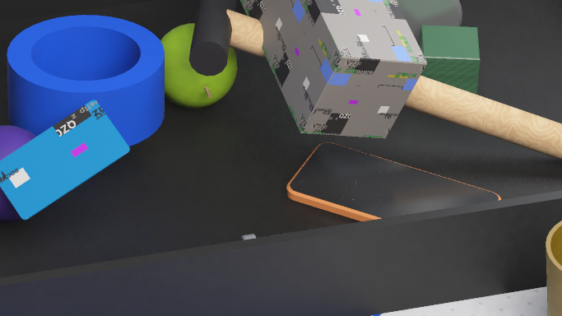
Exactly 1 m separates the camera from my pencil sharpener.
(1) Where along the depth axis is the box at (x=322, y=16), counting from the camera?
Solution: around 2.49 m
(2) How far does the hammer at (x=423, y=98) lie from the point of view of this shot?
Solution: around 2.57 m
